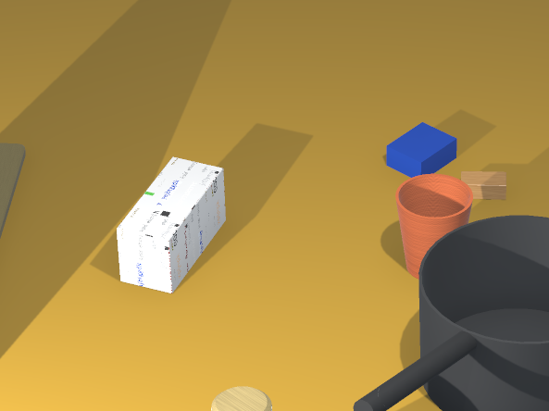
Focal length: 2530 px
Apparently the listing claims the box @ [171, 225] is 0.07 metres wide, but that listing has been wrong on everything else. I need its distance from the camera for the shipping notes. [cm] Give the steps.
Real size ≈ 8.5 cm
Edge pixels: (139, 201), (204, 248)
Size in pixels = √((204 - 139)² + (248 - 201)²) = 80 px
Depth = focal length · real size / size in pixels = 2530 · 8.5 / 80 = 268.8 cm
